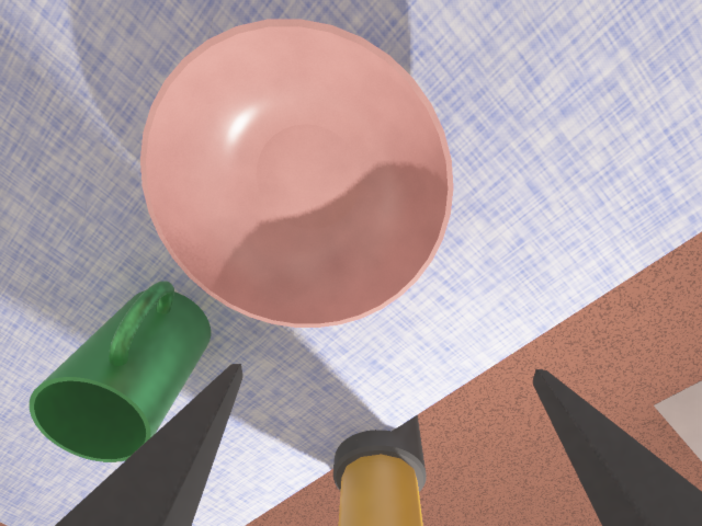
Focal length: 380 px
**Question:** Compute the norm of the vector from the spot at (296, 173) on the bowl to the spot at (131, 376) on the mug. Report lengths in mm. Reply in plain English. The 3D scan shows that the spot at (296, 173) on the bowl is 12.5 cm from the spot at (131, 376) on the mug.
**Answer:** According to the information above, 125 millimeters.

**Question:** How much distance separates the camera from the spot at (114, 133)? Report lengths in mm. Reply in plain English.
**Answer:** It's 194 millimeters away.

